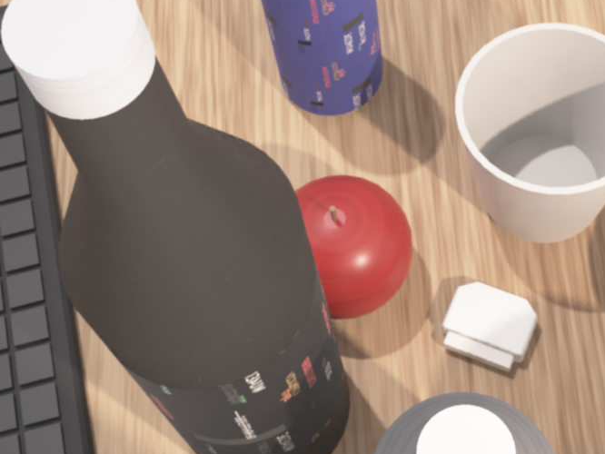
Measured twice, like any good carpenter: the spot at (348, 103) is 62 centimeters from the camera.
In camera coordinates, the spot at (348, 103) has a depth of 62 centimeters.
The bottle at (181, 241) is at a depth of 34 centimeters.
